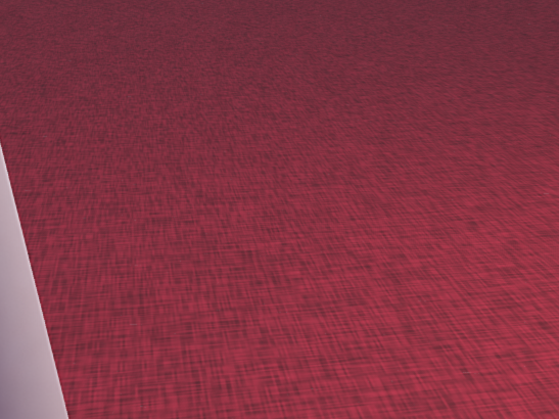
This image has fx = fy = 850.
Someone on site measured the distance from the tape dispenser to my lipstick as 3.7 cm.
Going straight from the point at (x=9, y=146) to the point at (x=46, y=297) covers 73.7 cm.
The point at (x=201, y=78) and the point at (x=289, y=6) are 164 cm apart.
